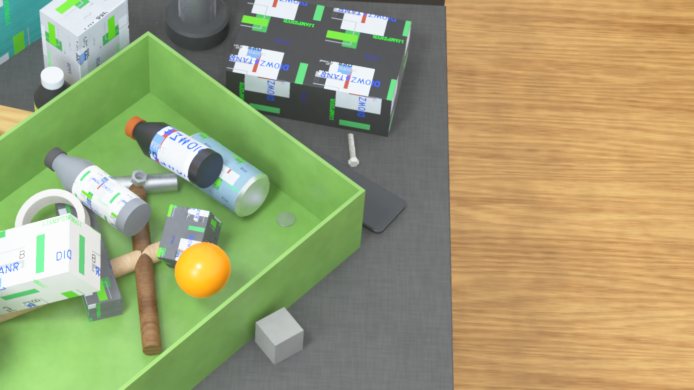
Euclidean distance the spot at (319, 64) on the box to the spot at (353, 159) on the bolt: 0.5 feet
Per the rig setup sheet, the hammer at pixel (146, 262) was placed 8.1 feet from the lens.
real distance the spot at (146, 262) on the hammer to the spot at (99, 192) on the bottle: 0.3 feet
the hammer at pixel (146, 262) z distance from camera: 8.1 feet
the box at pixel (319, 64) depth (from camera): 8.6 feet
